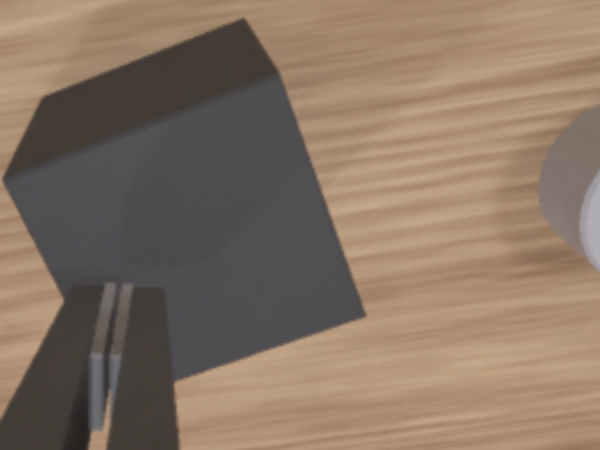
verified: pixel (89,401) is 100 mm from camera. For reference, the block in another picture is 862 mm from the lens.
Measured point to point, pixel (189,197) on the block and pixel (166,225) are 6 mm apart.
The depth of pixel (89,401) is 100 mm.
